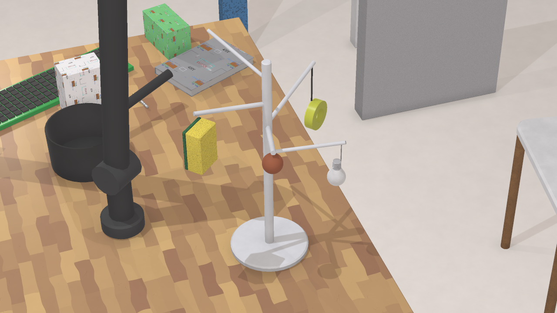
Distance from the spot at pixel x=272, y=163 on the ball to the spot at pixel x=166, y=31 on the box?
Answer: 88 cm
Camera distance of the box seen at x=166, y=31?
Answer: 291 cm
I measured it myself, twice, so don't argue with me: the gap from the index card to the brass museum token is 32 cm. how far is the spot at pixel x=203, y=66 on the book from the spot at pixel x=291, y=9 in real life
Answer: 180 cm
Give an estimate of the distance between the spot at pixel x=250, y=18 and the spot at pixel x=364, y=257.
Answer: 235 cm
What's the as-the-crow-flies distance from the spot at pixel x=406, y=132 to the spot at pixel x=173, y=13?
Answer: 128 cm
